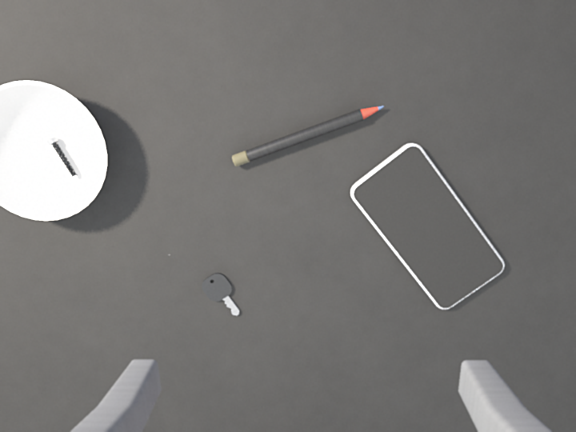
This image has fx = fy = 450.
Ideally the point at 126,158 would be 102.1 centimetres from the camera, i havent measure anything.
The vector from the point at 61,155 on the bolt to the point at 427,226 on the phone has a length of 34.2 centimetres.
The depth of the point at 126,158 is 41.3 centimetres.
